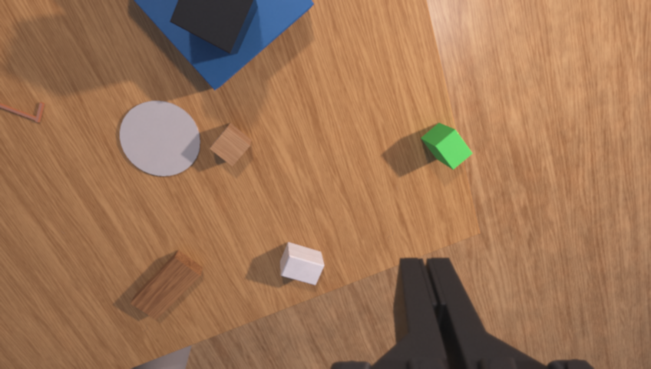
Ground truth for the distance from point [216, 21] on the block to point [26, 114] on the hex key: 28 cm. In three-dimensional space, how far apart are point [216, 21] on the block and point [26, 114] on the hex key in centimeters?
28 cm
